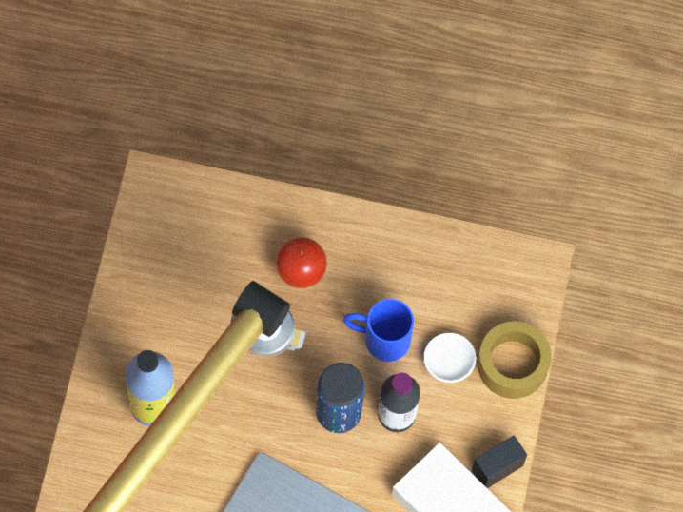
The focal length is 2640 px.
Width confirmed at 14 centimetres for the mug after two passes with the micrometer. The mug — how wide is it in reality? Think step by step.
Actual size = 14.0 cm (from the question)
Answer: 14.0 cm
